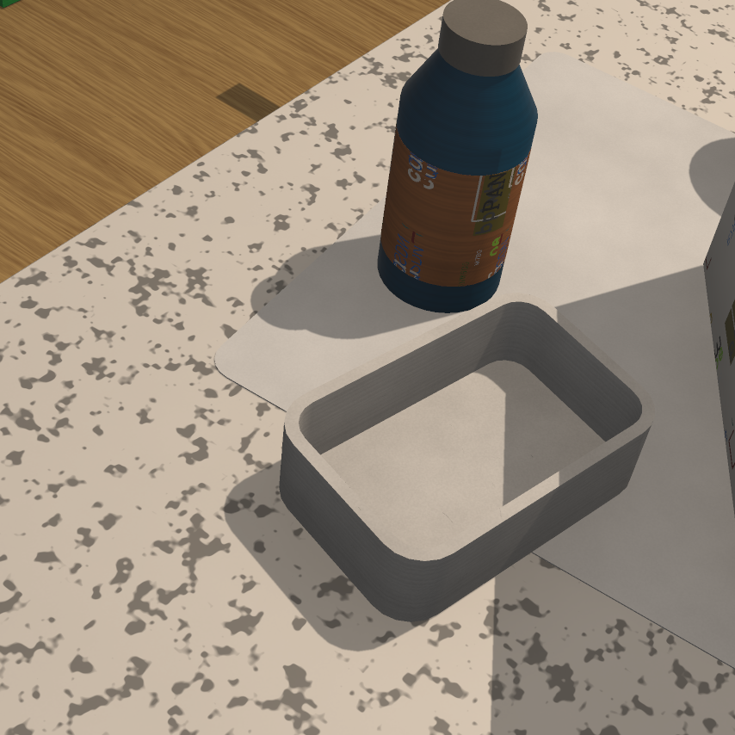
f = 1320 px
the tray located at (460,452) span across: 86 millimetres.
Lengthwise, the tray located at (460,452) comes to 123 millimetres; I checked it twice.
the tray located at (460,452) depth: 476 millimetres.
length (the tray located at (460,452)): 123 millimetres.
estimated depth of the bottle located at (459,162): 472 millimetres.
